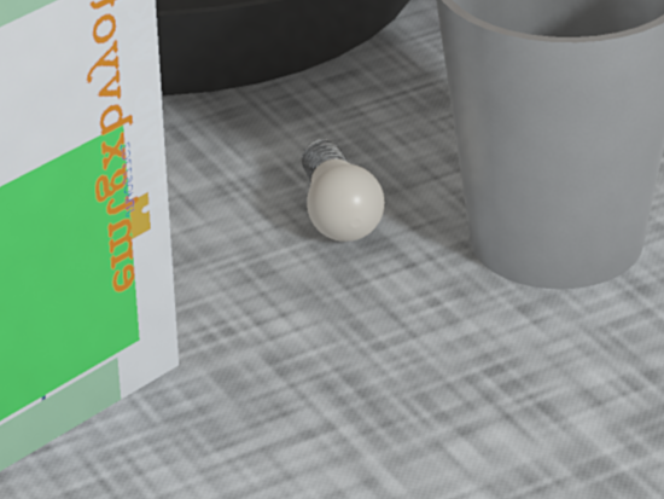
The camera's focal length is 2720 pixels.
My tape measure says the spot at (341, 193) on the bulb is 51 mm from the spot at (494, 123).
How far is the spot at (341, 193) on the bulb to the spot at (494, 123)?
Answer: It's 51 mm.
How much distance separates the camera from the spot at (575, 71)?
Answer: That's 614 mm.
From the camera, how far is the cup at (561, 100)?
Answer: Depth: 620 mm.
